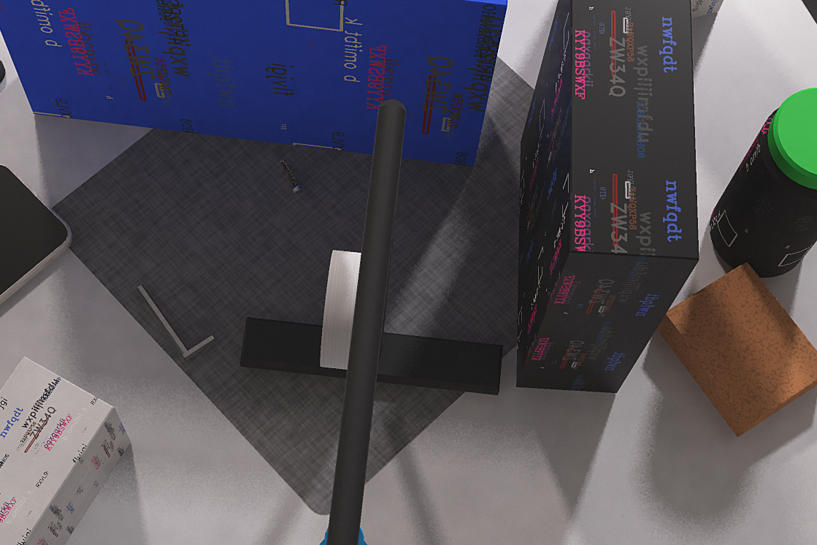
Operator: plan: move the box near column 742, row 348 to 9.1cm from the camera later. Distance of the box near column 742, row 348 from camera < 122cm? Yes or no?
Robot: yes
